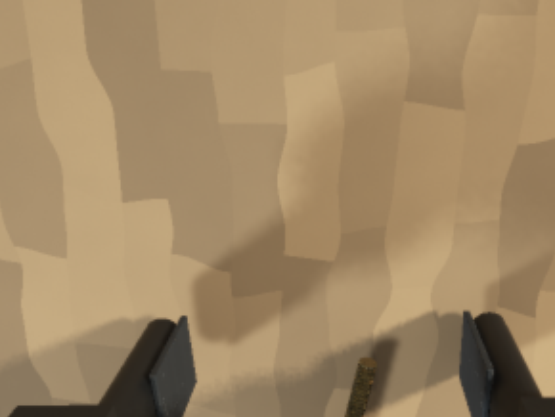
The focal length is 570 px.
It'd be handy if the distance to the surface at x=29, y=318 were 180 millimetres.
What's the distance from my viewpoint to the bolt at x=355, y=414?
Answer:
173 millimetres
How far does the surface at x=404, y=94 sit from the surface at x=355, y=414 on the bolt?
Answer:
97 millimetres
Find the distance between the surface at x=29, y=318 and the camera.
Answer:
190 millimetres
